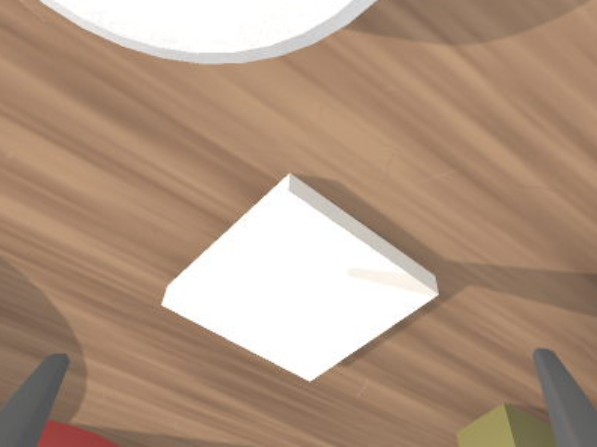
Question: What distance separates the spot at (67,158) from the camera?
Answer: About 16.3 cm.

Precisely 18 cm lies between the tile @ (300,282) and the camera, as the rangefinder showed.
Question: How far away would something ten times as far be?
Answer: 180 cm.

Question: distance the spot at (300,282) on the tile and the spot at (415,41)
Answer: About 8.3 cm.

